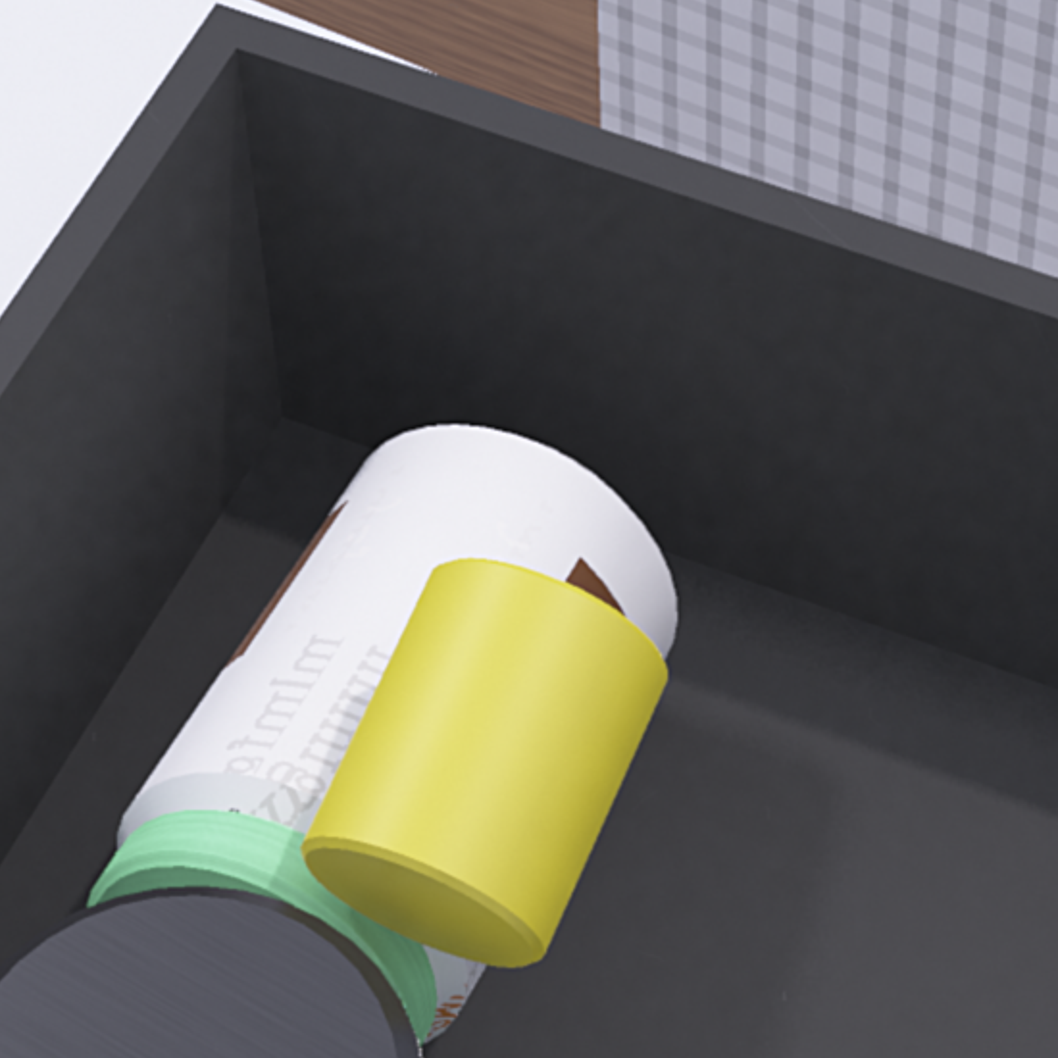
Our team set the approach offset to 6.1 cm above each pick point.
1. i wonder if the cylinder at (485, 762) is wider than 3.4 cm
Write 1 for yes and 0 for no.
1
